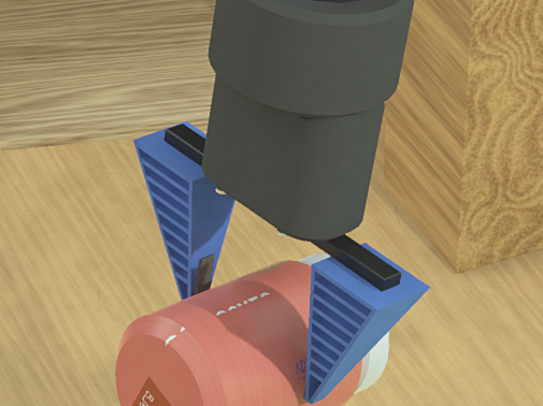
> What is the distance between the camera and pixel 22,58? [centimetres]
Somewhere near 255.6cm.
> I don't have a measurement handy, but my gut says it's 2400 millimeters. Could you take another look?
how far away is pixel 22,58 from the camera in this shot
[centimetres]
Roughly 255.6cm from the viewpoint.
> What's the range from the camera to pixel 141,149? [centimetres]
Approximately 112cm.
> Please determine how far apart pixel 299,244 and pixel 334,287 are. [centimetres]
I get 130cm.
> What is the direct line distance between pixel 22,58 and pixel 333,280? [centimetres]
About 152.9cm.
